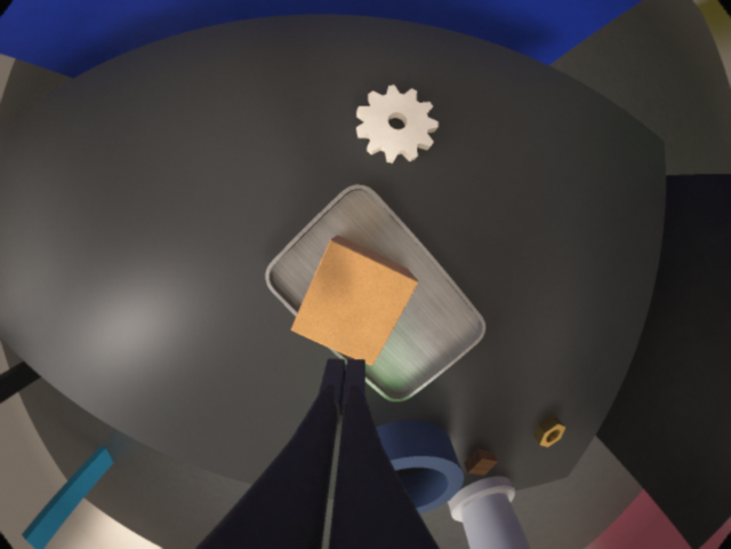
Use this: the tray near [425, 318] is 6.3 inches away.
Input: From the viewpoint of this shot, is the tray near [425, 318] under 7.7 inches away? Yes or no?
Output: yes
